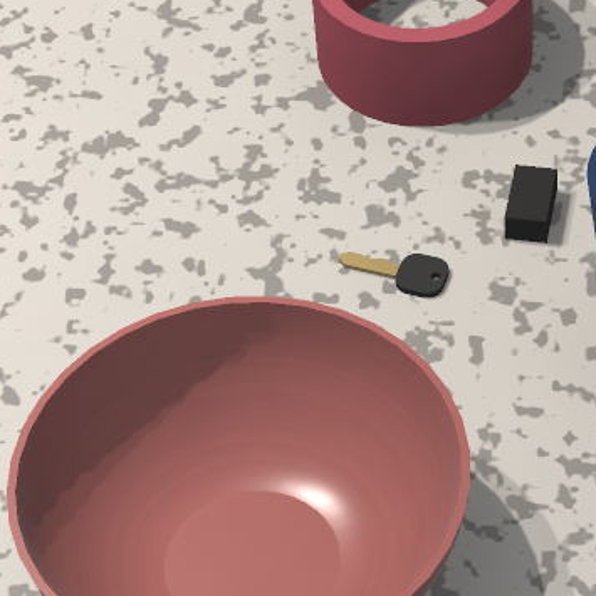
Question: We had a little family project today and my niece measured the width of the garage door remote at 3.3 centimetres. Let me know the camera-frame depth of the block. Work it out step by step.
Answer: True size ≈ 1.8 cm
Edge pixels: (509, 199), (554, 207)
Apparent size = √((554 − 509)² + (207 − 199)²) = 46 px
Focal length ≈ 2490 px
Depth = focal length × true size ÷ apparent size = 2490 × 1.8 ÷ 46 = 97.4 cm
